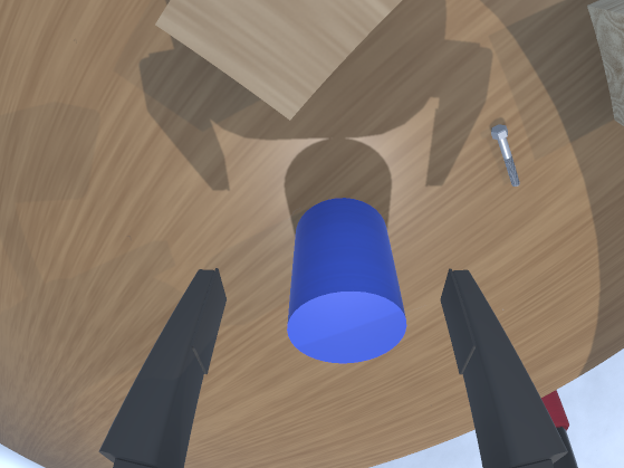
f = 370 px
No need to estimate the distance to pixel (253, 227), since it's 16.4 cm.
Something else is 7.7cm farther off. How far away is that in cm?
24.1cm
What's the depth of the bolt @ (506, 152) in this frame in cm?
13.1cm
